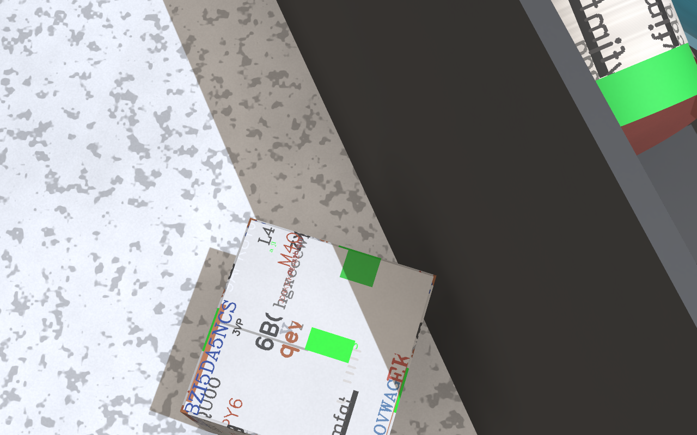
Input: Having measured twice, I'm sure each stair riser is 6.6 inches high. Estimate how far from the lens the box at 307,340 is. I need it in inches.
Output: About 11.7 inches.
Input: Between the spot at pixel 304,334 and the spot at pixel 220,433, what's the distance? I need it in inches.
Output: Around 2.6 inches.
